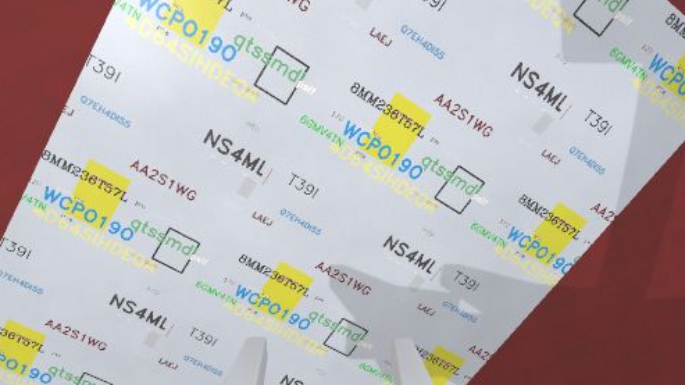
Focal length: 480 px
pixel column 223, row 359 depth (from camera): 22 cm
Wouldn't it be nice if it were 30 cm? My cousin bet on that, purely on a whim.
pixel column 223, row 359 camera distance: 22 cm
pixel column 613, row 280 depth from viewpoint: 21.9 cm
